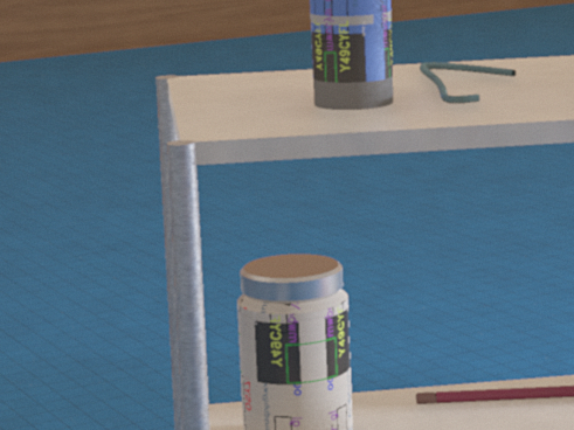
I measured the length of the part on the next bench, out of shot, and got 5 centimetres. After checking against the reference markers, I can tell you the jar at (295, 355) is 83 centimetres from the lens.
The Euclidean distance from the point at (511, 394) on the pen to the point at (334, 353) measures 11.3 centimetres.
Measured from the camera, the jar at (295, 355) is 83 centimetres away.
